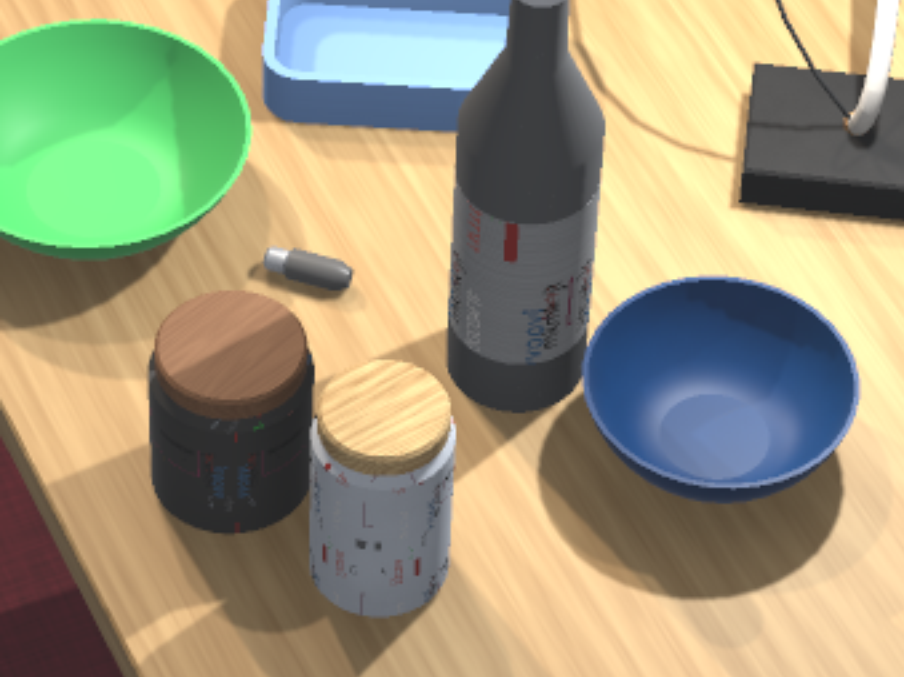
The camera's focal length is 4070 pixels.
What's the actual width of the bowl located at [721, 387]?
0.15m

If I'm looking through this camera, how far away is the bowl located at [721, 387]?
2.22m

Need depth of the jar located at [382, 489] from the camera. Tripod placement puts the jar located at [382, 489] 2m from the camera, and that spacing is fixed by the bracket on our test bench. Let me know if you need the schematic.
2m

